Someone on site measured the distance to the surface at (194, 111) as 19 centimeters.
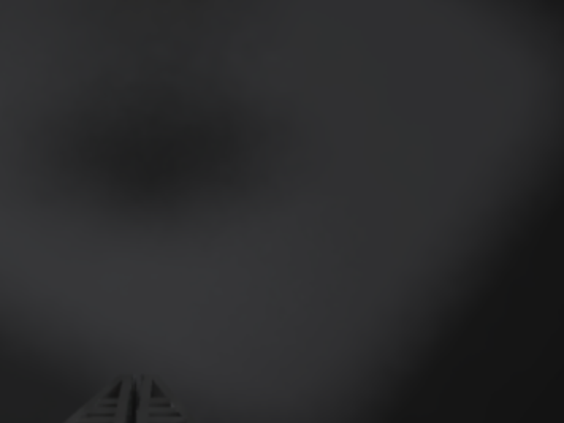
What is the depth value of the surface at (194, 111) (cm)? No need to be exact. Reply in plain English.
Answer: The depth is 19 centimeters.
